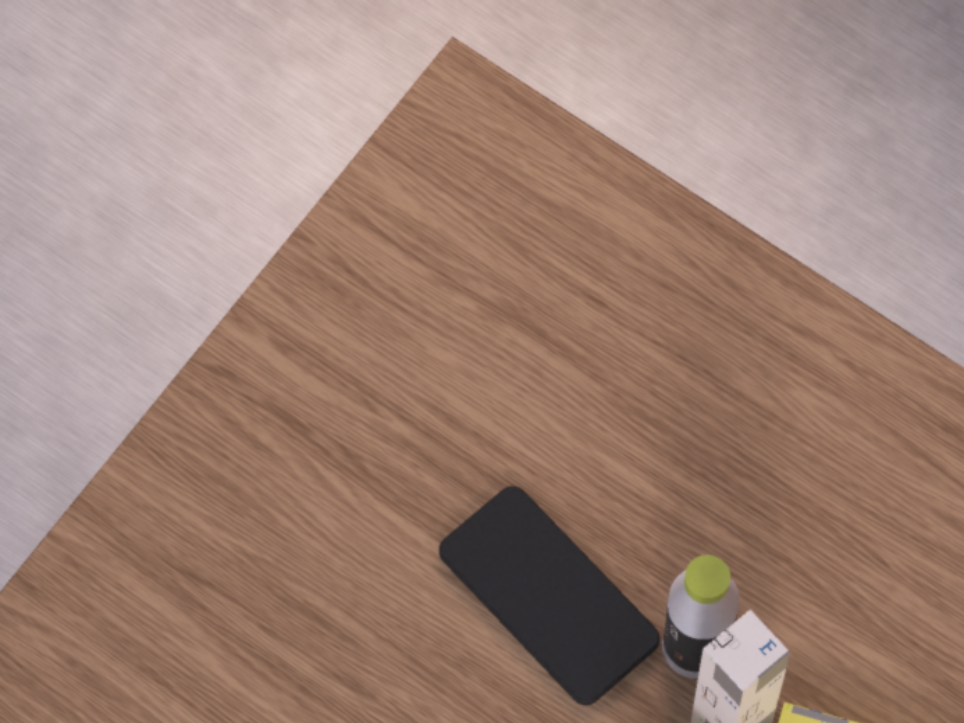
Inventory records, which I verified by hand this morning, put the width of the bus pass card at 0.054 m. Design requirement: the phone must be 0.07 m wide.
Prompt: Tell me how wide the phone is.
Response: 0.08 m

